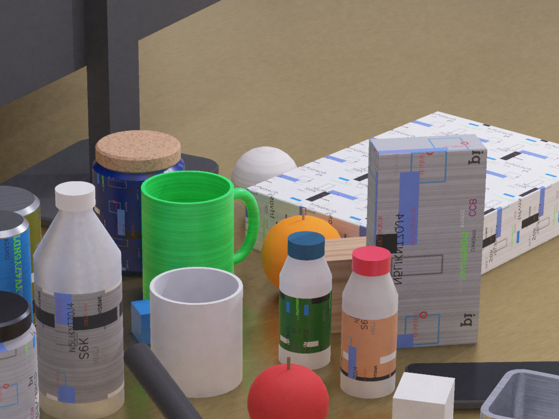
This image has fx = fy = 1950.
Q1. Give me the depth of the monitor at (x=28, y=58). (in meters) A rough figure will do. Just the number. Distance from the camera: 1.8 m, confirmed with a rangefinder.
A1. 1.8

